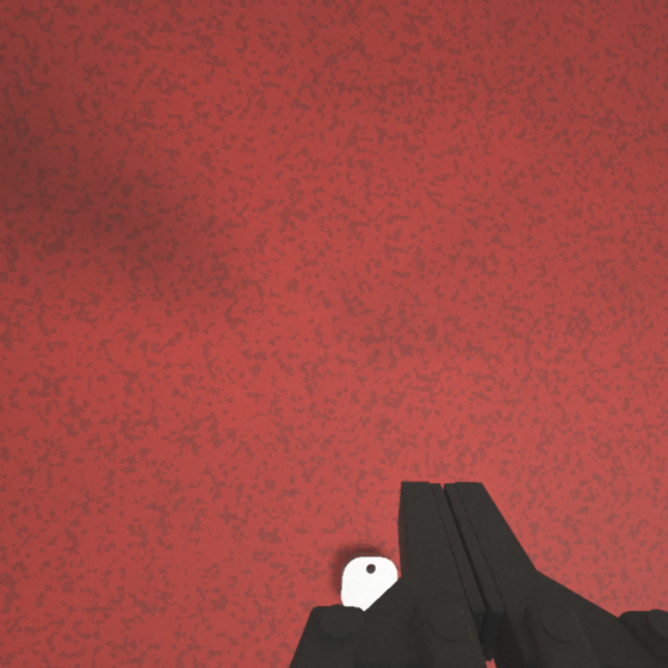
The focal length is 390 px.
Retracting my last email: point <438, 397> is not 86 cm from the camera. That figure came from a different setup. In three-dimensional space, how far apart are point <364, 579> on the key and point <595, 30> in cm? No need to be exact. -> 24 cm
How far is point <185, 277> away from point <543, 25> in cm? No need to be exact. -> 18 cm
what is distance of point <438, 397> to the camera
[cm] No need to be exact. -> 15 cm
